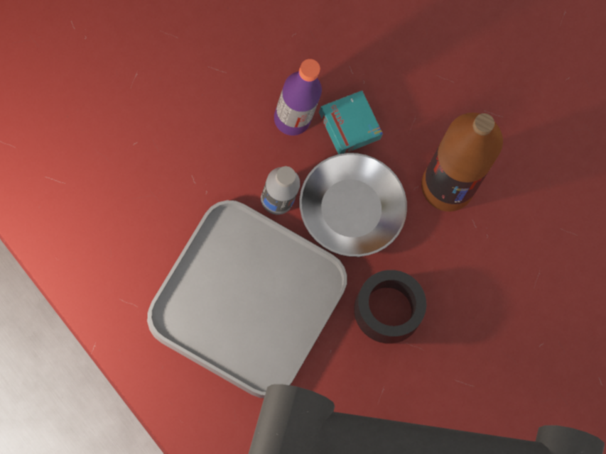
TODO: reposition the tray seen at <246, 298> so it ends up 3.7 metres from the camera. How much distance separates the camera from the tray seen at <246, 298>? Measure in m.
It's 3.97 metres away.
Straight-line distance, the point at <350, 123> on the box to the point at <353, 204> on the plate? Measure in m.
Straight line: 0.13 metres.
